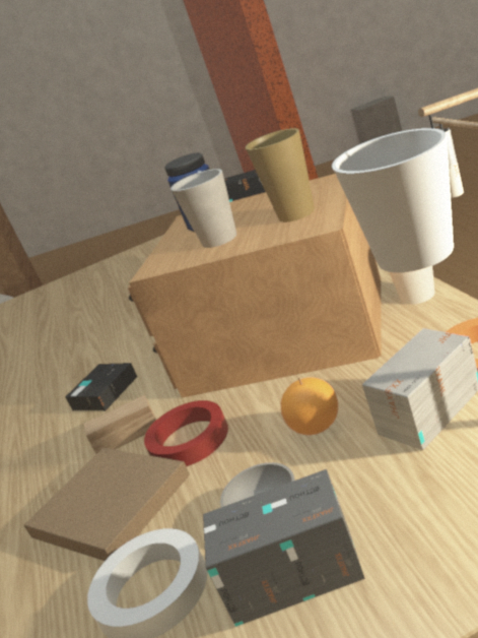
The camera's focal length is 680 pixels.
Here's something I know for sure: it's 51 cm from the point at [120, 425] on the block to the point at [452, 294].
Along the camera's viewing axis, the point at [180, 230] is 107 cm out.
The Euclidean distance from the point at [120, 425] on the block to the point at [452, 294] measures 51 cm.
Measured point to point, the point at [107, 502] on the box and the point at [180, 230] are 43 cm apart.
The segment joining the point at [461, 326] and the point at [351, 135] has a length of 346 cm.
